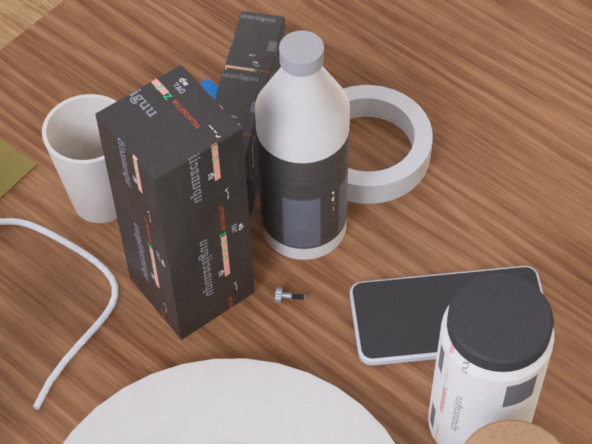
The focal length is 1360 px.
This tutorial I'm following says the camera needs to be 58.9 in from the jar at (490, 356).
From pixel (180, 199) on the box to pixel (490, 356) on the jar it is 8.8 in.
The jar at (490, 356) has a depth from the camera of 33 in.
